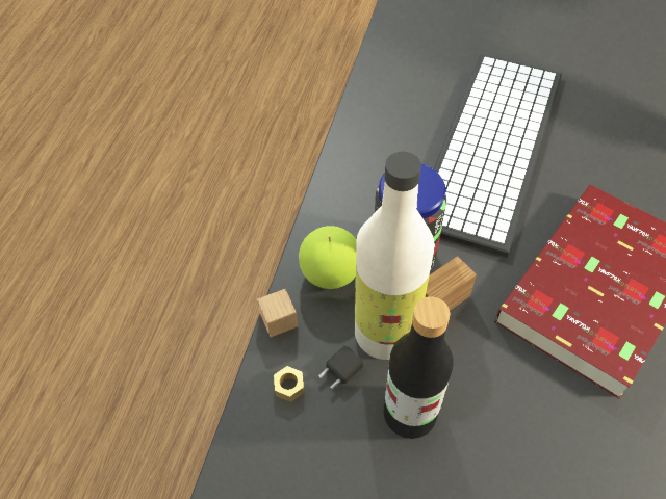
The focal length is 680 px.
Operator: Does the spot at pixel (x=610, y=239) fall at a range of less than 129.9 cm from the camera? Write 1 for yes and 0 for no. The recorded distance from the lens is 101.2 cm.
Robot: 1
